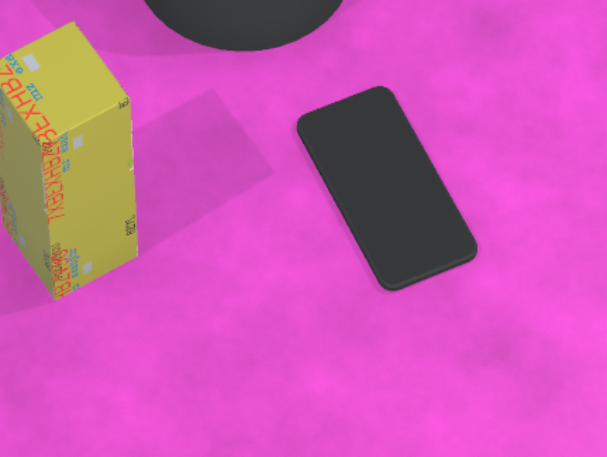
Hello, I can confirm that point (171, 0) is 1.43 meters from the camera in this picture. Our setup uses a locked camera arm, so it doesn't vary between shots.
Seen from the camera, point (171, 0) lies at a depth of 1.43 meters.
